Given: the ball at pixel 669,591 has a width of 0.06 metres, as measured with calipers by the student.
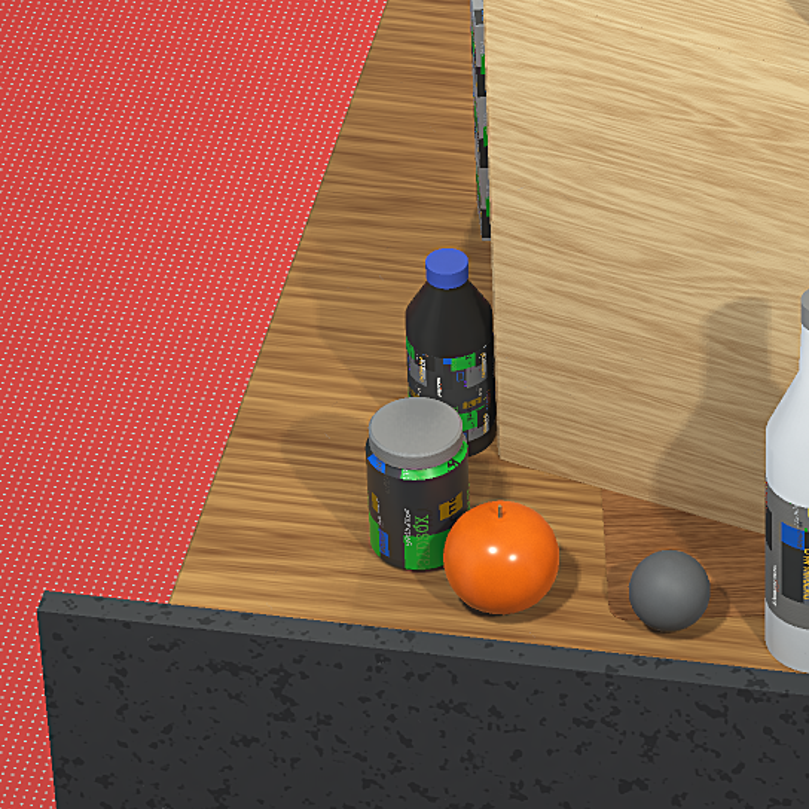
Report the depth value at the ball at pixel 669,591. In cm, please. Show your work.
True size ≈ 6.0 cm (as stated)
Opposite edges: (629, 591), (710, 591)
Size in the image = 710 - 629 = 81 px
Focal length ≈ 5990 px
Depth = focal length × true size / size in the image = 5990 × 6.0 / 81 = 443.7 cm
